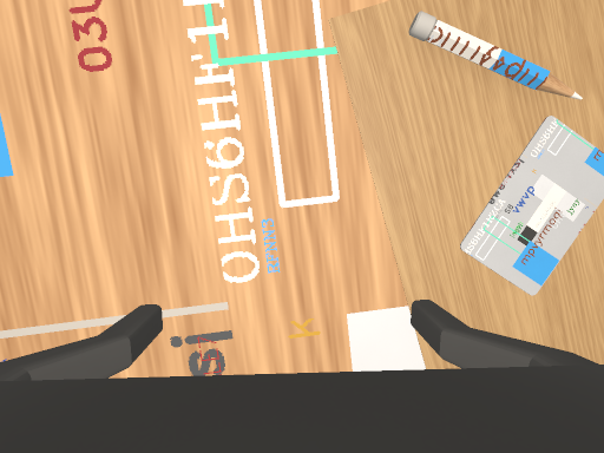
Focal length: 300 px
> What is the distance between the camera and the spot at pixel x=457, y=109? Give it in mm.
159
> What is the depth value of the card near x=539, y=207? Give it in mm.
166
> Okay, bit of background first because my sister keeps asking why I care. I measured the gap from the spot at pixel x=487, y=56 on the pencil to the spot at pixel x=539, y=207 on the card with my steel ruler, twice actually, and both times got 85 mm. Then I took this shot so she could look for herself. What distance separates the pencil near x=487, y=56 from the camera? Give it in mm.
147
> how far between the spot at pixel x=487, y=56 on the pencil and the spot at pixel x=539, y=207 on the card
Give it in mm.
85
